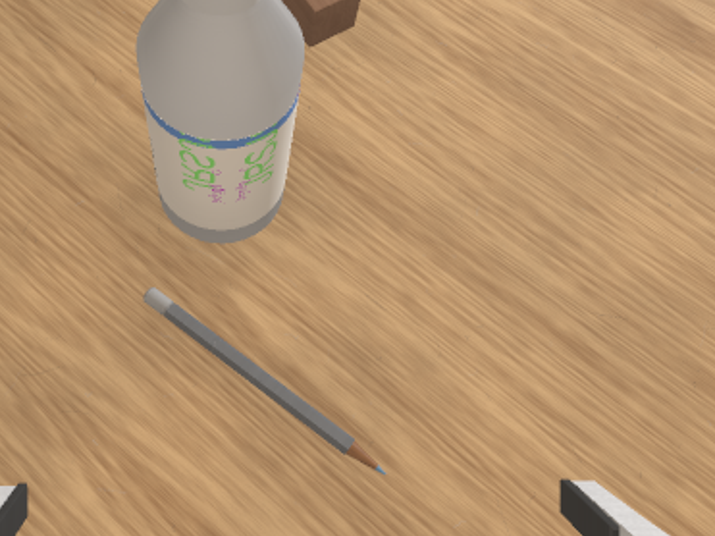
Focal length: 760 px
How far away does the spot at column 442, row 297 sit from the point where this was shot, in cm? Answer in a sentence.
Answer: The distance between the lens and the spot at column 442, row 297 is 35.2 centimeters.
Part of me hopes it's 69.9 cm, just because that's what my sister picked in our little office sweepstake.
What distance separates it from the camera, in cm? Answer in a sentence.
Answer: The distance between the lens and the spot at column 442, row 297 is 35.2 centimeters.
